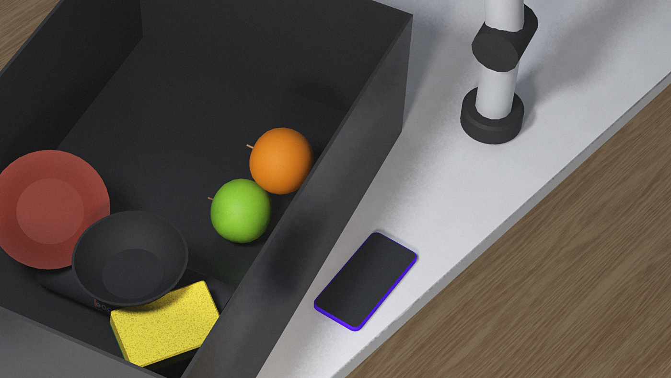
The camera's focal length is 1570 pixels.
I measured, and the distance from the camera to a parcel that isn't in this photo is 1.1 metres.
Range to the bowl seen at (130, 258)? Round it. 1.8 metres.
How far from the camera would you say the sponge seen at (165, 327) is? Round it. 1.8 metres.
